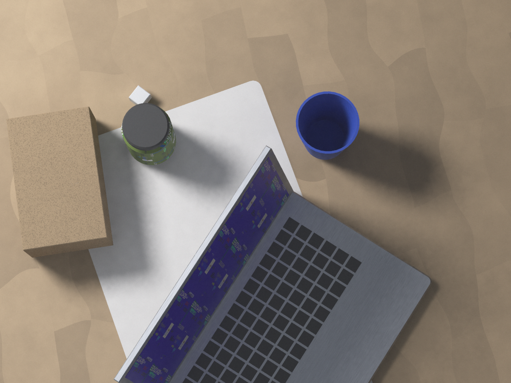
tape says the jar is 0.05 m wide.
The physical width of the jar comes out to 0.05 m.
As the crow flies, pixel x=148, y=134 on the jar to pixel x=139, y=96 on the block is 0.09 m.
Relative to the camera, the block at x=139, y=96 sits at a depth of 1.63 m.
